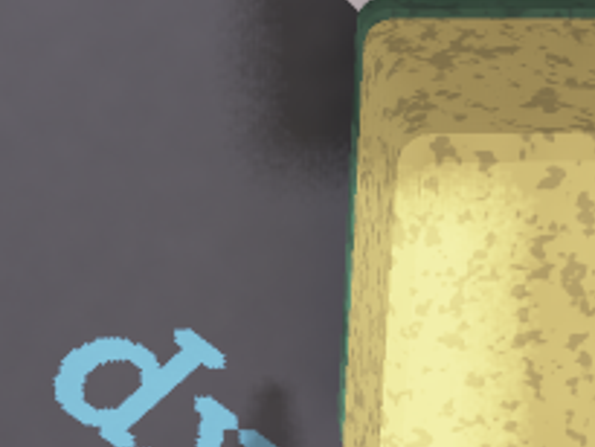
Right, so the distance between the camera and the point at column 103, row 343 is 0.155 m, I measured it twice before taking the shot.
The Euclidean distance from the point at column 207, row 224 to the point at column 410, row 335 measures 0.033 m.
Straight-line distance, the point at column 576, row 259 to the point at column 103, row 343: 0.053 m.
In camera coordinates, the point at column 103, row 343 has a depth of 0.155 m.
